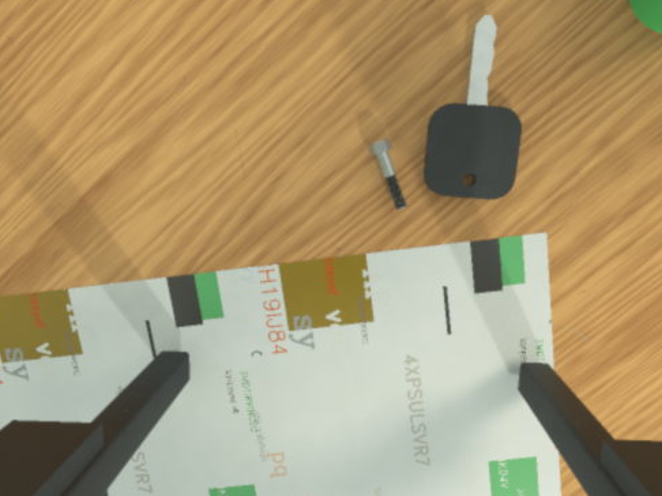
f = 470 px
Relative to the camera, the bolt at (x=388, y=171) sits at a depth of 5.6 in.
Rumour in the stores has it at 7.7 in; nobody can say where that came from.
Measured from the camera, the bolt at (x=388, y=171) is 5.6 in away.
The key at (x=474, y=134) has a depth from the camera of 5.5 in.
